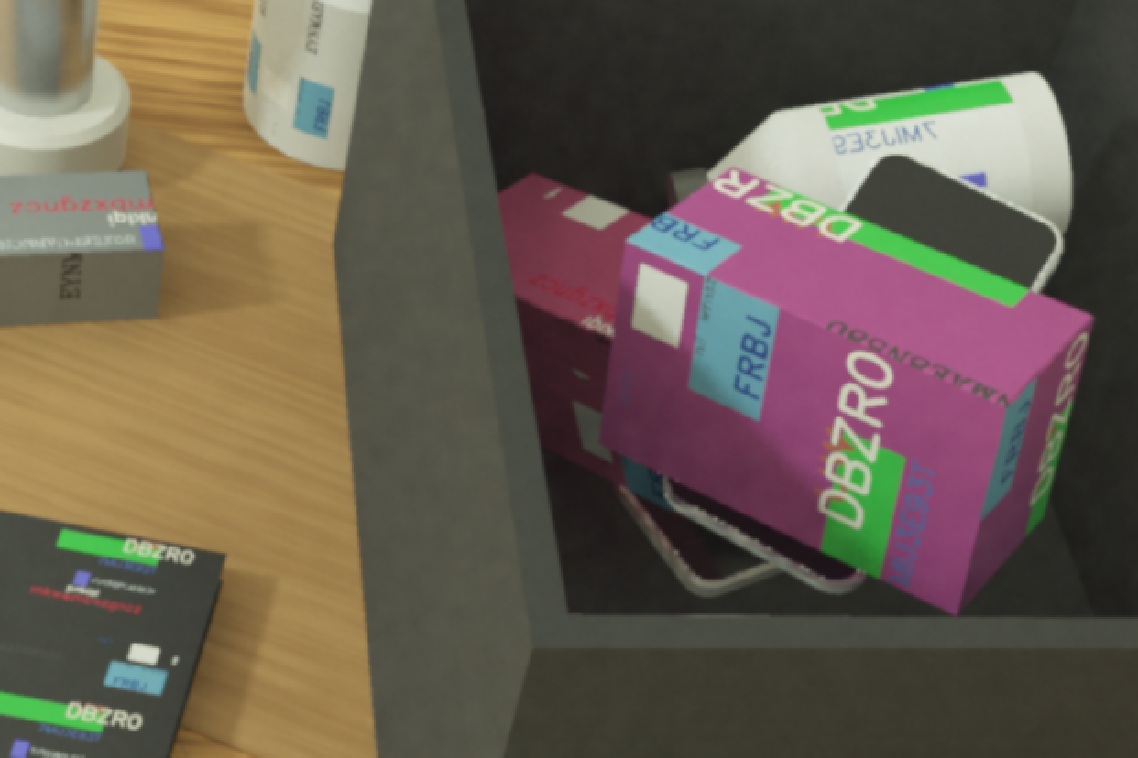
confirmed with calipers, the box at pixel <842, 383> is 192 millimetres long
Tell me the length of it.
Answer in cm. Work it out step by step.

Physical size = 19.2 cm (given)
Answer: 19.2 cm
